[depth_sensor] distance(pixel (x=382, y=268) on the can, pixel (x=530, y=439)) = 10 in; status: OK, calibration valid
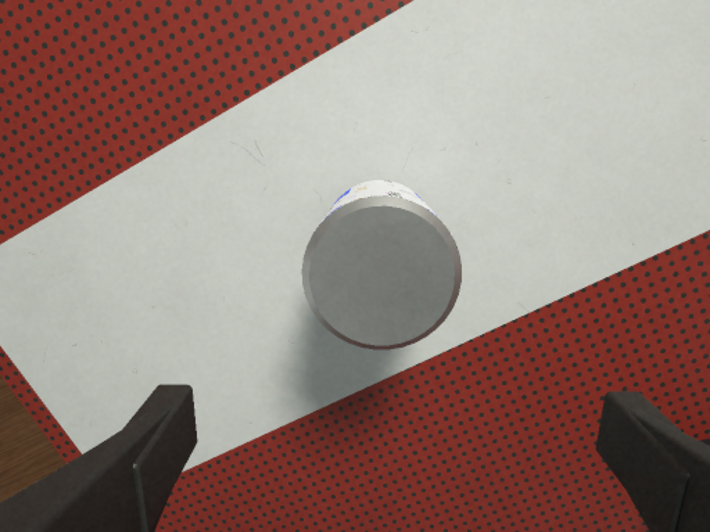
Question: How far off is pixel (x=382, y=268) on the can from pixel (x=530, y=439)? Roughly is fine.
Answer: Straight line: 10 in.

